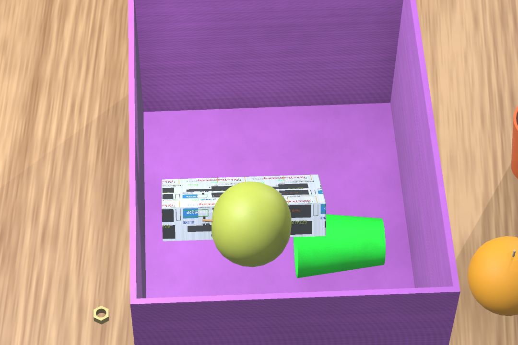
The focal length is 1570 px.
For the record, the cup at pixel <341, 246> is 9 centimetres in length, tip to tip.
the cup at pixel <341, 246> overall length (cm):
9
